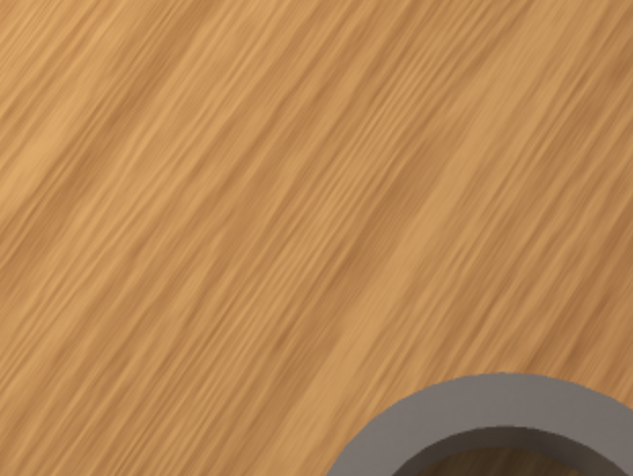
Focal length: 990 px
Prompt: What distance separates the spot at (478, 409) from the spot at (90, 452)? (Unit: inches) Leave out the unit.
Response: 5.1

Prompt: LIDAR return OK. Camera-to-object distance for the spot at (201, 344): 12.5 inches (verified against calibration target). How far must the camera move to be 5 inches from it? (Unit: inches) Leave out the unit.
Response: 7.5

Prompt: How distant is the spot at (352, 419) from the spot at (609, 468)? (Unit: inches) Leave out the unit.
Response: 3.1

